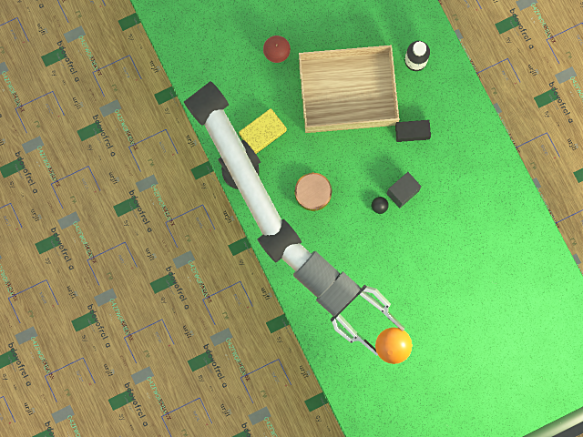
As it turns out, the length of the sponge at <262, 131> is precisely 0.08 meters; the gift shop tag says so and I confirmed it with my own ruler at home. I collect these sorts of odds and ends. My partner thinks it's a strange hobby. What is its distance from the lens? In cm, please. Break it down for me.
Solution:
Actual span ≈ 8.0 cm (your figure)
Opposite edges: (248, 142), (279, 119)
Span in pixels = √((279 − 248)² + (142 − 119)²) = 39 px
Focal length ≈ 1590 px
Depth = focal length × actual span ÷ span in pixels = 1590 × 8.0 ÷ 39 = 326.2 cm
